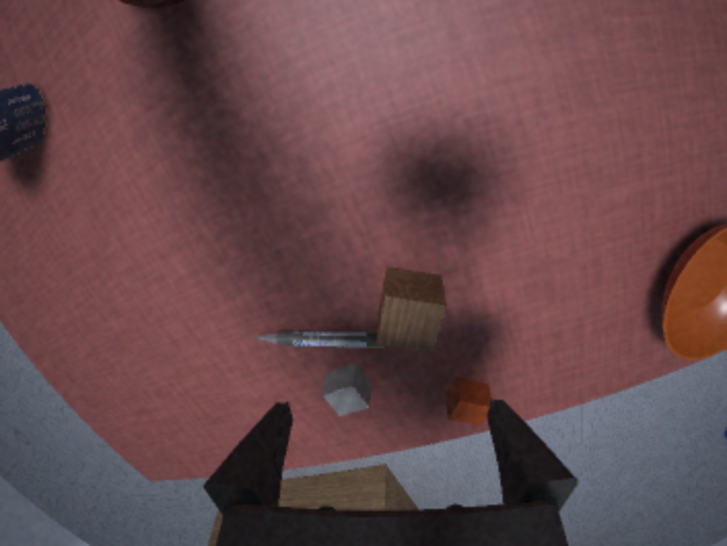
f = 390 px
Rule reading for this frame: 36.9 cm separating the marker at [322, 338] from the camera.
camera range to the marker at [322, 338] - 36.9 cm.
